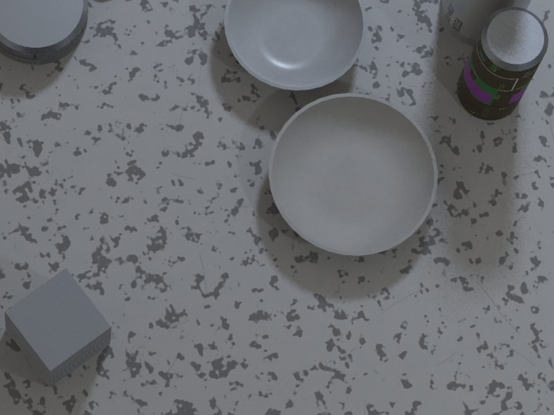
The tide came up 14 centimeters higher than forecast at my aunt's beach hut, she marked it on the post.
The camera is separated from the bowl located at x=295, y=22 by 215 centimeters.
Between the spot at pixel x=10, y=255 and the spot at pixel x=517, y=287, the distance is 41 centimeters.
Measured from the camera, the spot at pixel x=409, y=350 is 208 centimeters away.
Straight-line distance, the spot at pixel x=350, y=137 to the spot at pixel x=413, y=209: 8 centimeters.
